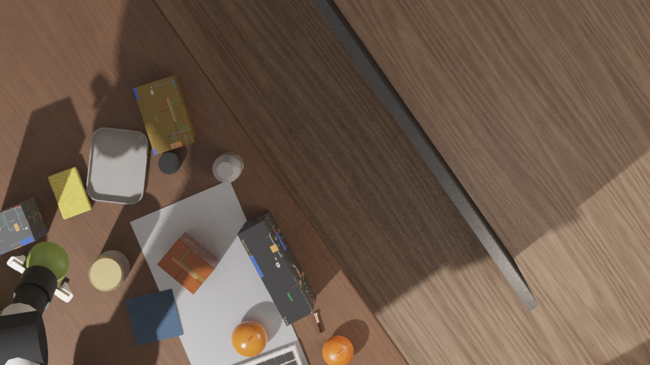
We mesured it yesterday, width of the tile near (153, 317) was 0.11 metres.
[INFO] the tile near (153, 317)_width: 0.11 metres
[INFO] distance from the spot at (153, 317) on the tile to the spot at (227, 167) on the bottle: 0.43 metres
